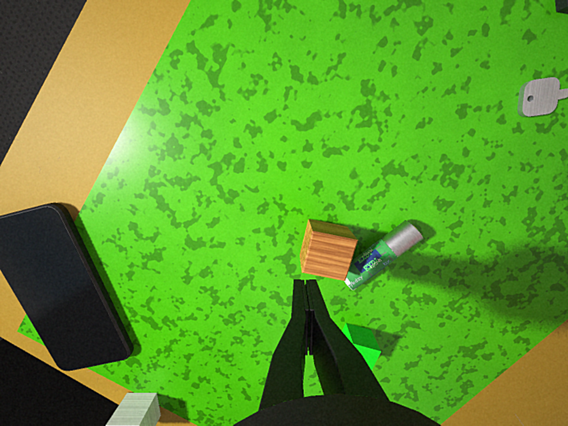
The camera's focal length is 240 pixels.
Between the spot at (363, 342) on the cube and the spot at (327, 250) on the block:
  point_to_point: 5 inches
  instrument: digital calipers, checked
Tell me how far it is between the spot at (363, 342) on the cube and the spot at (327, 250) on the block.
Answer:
5 inches
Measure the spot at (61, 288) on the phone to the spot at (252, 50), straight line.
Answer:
around 12.9 inches
